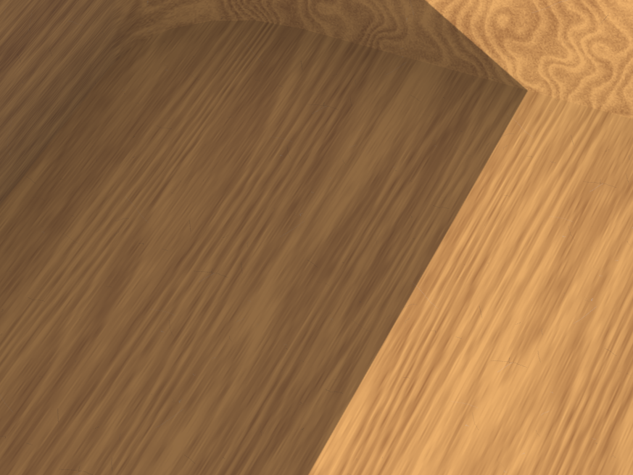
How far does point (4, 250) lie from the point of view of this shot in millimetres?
The camera is 587 mm from point (4, 250).
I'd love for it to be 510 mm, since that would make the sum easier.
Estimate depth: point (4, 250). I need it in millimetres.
587 mm.
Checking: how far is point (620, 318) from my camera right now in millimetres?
Roughly 583 mm from the viewpoint.
